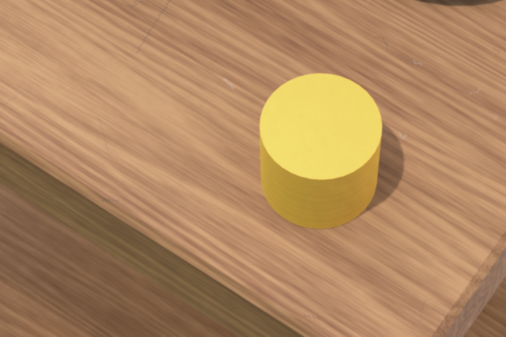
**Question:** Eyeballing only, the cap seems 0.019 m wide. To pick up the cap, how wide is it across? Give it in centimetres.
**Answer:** 2.8

